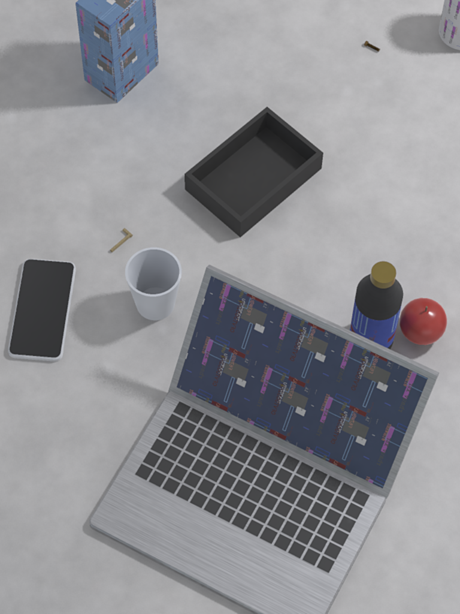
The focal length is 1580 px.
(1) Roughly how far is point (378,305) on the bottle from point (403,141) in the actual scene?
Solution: 0.36 metres
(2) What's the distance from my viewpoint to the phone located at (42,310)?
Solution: 2.03 metres
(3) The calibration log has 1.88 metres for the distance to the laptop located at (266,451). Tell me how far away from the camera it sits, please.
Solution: 1.88 metres
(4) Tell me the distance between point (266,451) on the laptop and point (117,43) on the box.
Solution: 0.57 metres
